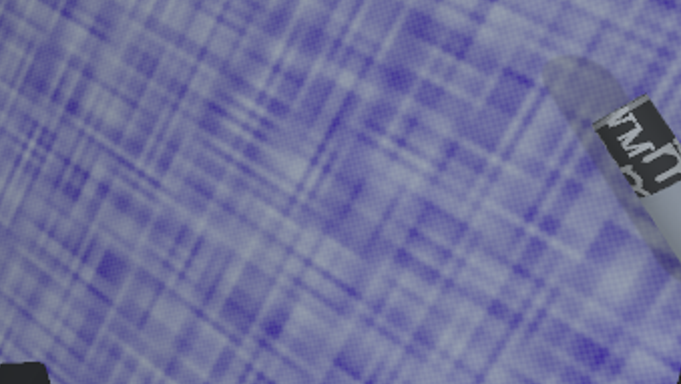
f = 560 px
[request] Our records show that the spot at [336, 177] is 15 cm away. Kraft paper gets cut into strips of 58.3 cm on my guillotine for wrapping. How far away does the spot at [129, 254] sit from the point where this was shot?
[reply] The depth is 17.2 cm.
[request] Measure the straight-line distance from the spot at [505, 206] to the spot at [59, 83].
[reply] 13.8 cm
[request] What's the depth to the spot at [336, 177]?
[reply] It's 15 cm away.
